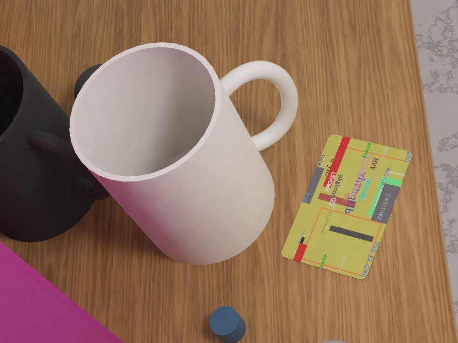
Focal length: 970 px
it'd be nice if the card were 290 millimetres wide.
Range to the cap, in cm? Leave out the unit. 54.7
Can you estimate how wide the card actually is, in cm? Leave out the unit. 5.4
